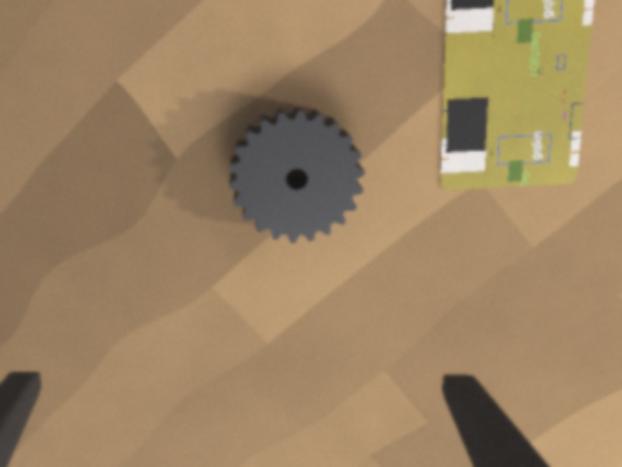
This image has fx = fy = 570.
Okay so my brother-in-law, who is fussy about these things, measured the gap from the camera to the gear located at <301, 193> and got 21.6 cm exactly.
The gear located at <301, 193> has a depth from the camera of 21.6 cm.
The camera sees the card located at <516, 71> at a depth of 22.3 cm.
